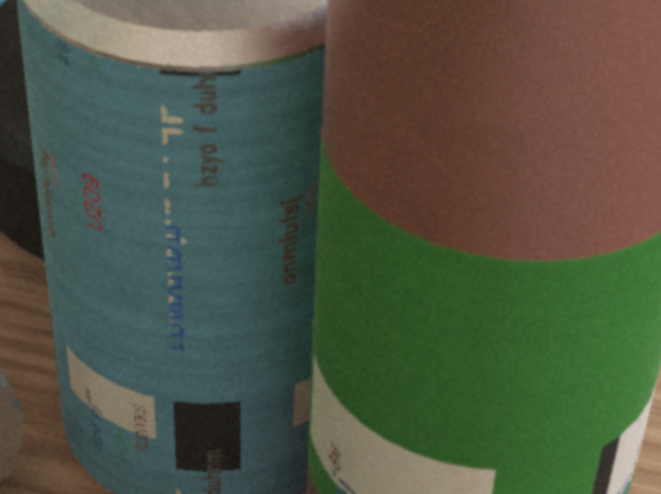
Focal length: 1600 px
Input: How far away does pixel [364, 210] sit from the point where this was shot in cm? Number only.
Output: 23.7
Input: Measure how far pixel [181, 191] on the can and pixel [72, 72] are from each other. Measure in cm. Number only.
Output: 2.7
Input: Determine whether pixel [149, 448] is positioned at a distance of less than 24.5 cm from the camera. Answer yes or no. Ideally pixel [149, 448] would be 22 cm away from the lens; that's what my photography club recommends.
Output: no
